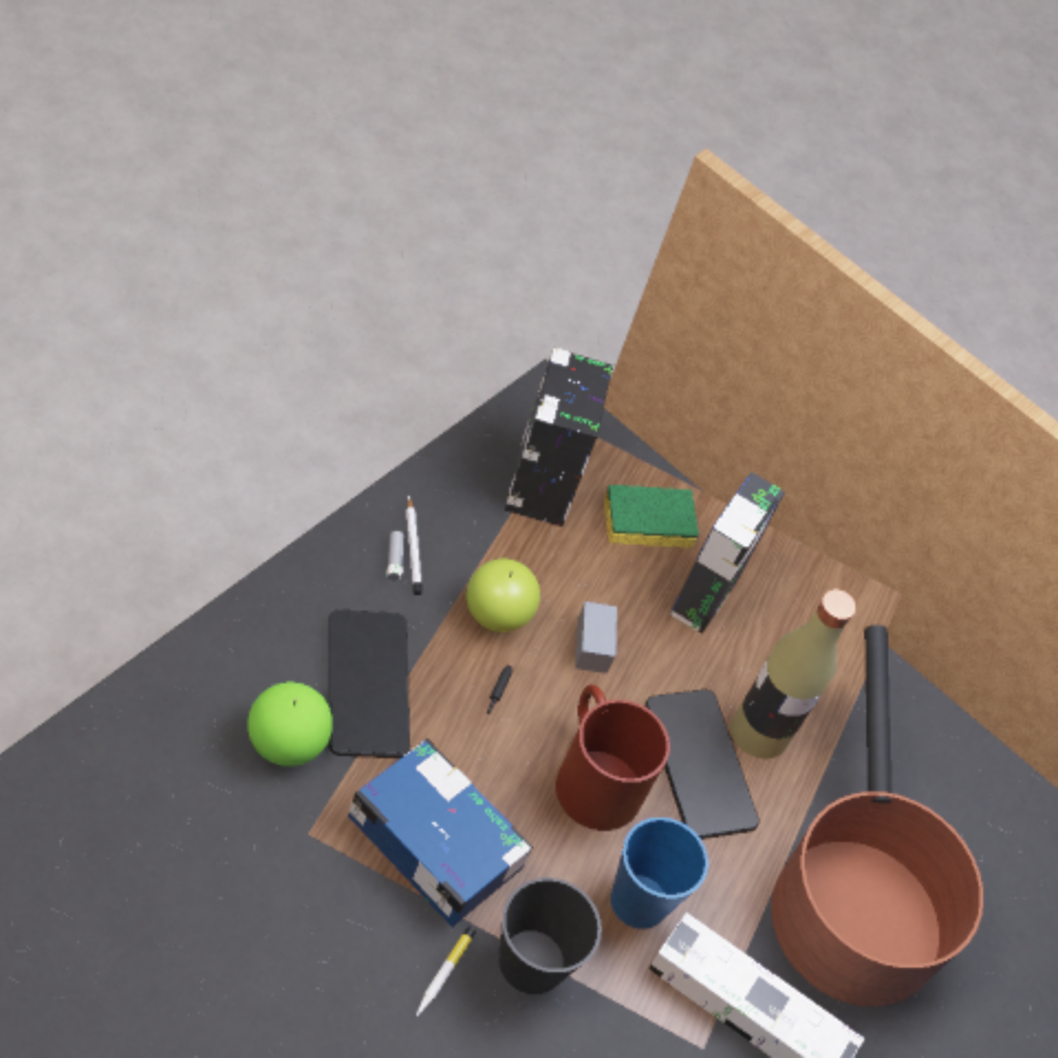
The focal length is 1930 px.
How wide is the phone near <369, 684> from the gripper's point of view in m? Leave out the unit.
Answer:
0.07
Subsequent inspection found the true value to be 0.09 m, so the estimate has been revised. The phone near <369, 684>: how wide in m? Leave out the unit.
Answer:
0.09
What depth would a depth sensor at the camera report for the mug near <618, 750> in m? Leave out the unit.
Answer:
2.26
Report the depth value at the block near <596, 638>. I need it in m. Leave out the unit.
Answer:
2.32
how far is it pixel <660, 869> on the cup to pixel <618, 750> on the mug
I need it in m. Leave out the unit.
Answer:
0.16
